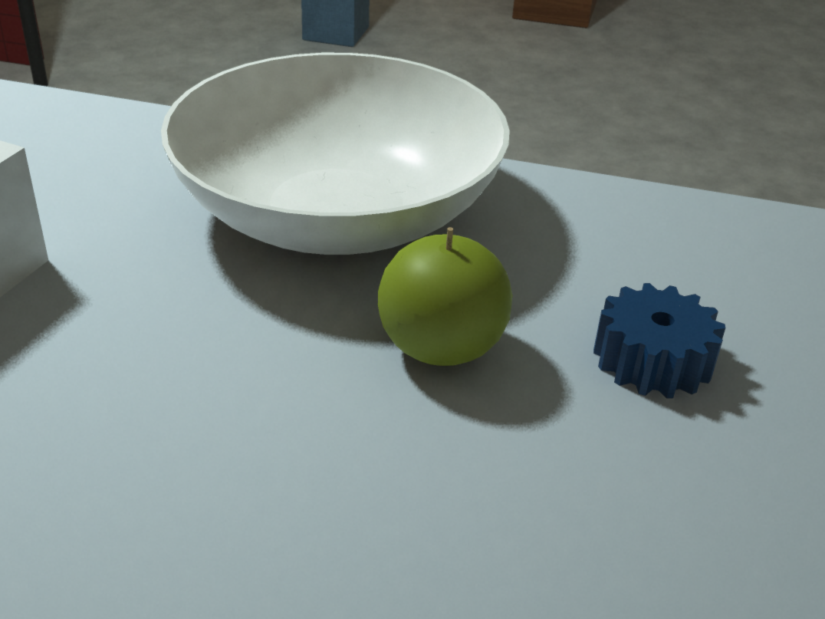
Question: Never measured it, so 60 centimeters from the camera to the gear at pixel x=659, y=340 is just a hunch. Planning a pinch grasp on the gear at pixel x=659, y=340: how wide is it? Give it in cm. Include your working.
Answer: Distance from the camera ~ 45.8 cm
Endpoints: (598, 327), (718, 353)
Size in the image = sqrt((718 - 598)**2 + (353 - 327)**2) = 123 px
Focal length ~ 1020 px
Actual size = distance from the camera * size in the image / focal length = 45.8 * 123 / 1020 = 5.5 cm
